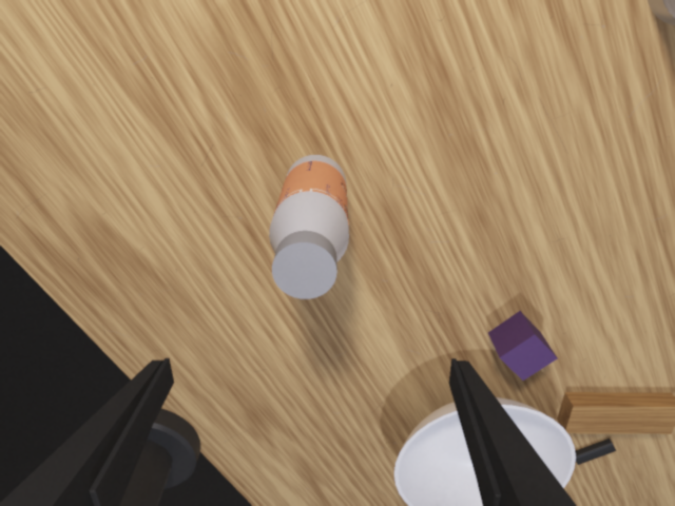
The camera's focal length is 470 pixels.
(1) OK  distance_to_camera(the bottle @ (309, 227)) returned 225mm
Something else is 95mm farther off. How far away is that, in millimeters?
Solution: 320
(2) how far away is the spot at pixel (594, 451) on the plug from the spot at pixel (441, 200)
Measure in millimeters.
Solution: 297
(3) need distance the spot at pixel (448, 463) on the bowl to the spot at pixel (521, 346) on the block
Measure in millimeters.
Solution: 166
